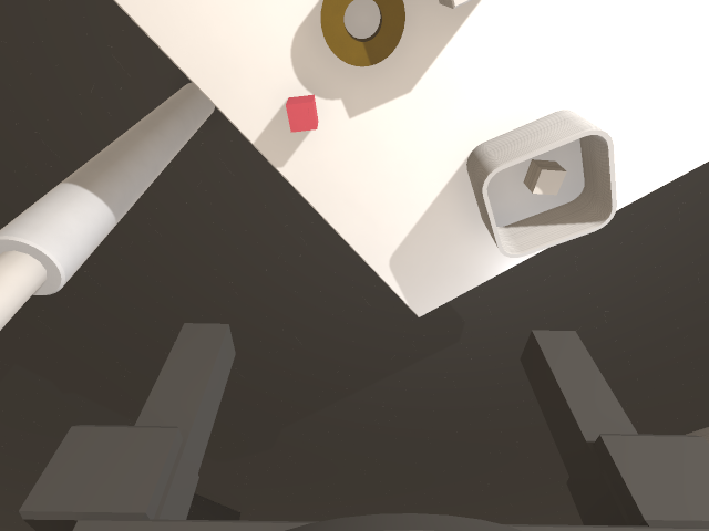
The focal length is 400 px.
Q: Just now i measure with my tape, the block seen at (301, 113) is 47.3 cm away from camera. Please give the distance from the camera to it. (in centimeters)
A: 47.3 cm
